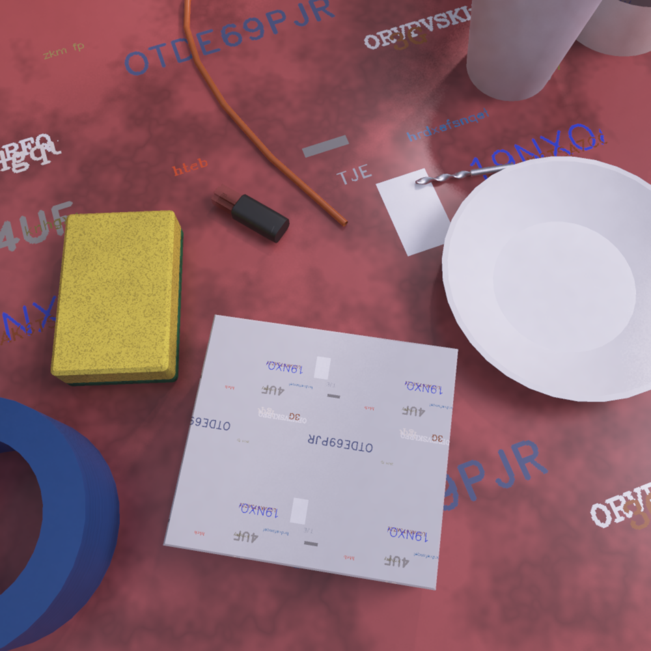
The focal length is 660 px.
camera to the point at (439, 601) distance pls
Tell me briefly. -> The point at (439, 601) sits about 31.5 centimeters away.
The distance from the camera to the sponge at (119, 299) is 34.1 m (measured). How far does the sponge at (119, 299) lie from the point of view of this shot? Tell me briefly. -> That 34.1 m doesn't fit this picture. I'd estimate 34.1 centimeters.
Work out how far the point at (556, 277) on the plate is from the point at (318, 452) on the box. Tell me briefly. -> That's roughly 17.1 centimeters.
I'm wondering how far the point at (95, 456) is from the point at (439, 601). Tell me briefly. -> Approximately 18.2 centimeters.
